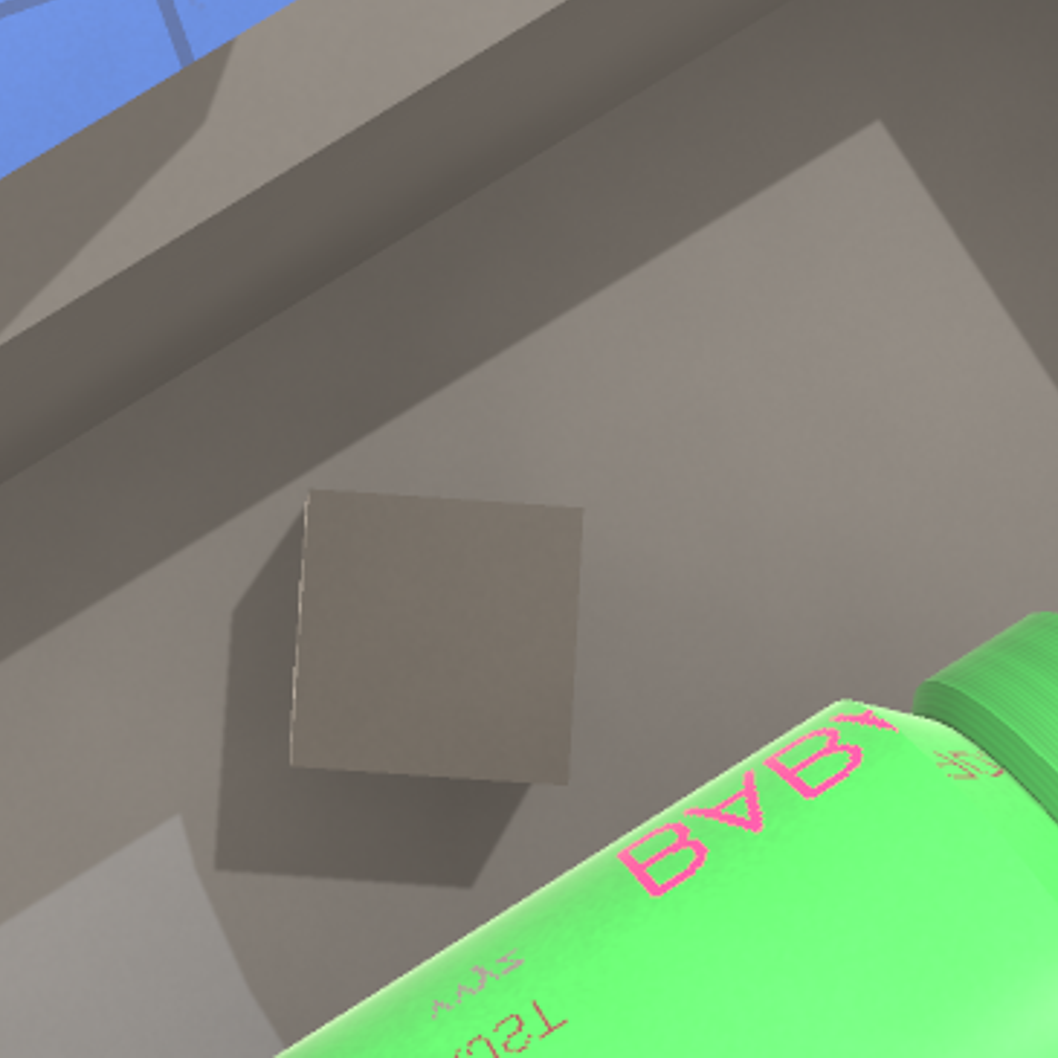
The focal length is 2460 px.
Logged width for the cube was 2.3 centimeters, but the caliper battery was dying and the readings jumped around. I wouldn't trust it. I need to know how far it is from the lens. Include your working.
Physical size ≈ 2.4 cm
Edge pixels: (300, 628), (575, 646)
Size in the image = sqrt((575 - 300)^2 + (646 - 628)^2) = 276 px
Depth = focal length * physical size / size in the image = 2460 * 2.4 / 276 = 21.4 cm
